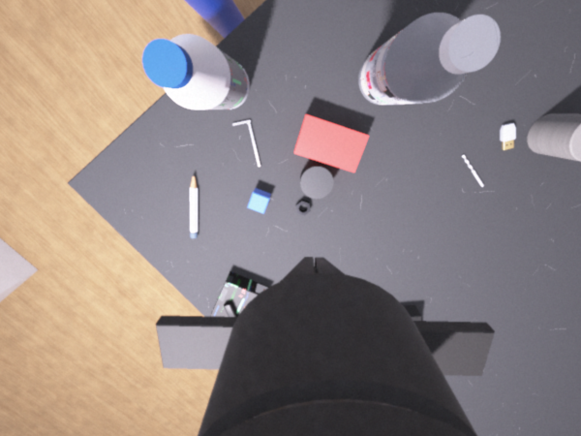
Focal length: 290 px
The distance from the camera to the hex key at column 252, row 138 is 14.9 inches.
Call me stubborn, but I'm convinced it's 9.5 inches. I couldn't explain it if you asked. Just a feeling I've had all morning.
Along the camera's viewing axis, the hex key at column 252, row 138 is 14.9 inches out.
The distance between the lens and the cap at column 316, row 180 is 14.5 inches.
